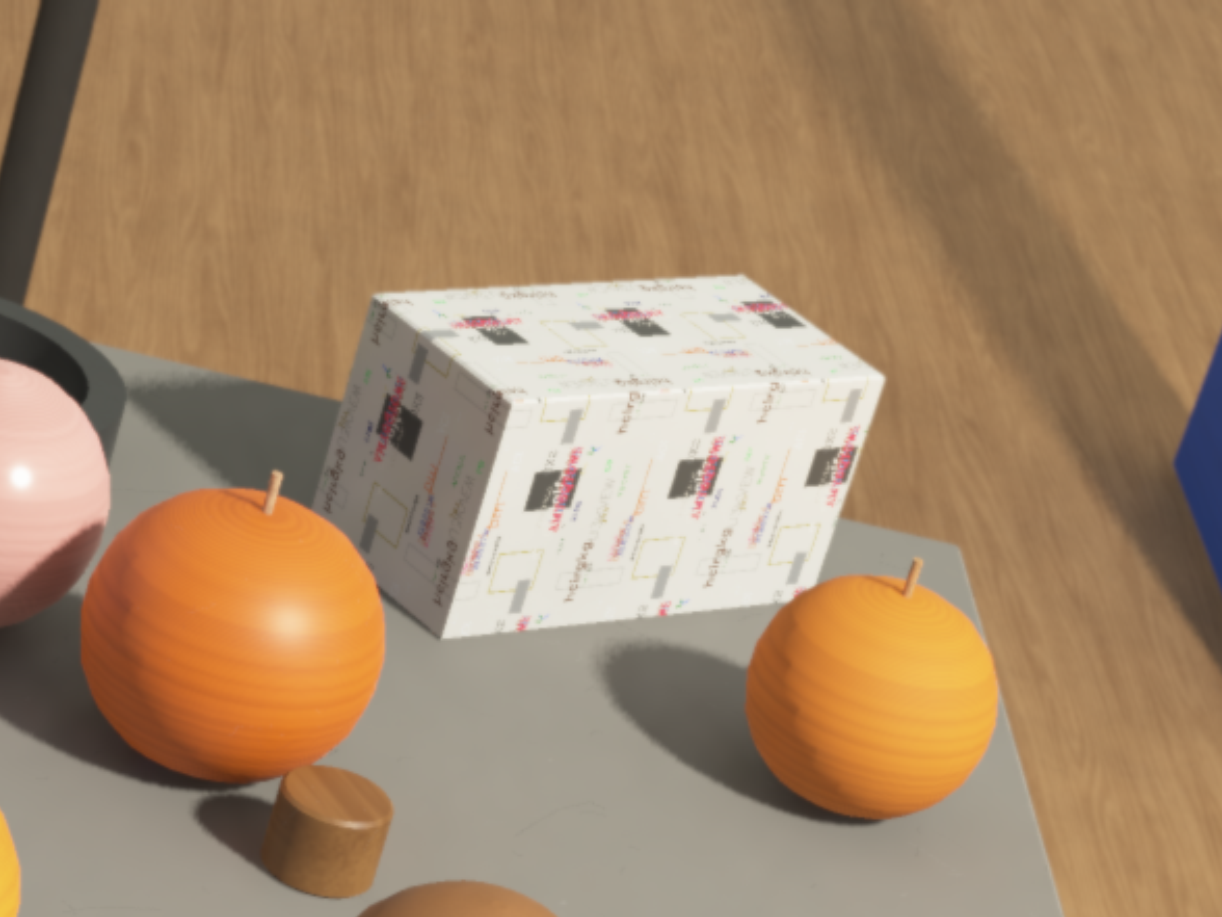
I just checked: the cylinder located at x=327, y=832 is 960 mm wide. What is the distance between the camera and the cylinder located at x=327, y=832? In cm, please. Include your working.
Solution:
960 mm can't be right, so I'll go by the picture.
Actual size: about 2.7 cm
Endpoints: (270, 815), (382, 847)
Size in the image = sqrt((382 - 270)^2 + (847 - 815)^2) = 116 px
Focal length: about 4930 px
Depth = focal length * actual size / size in the image = 4930 * 2.7 / 116 = 114.8 cm
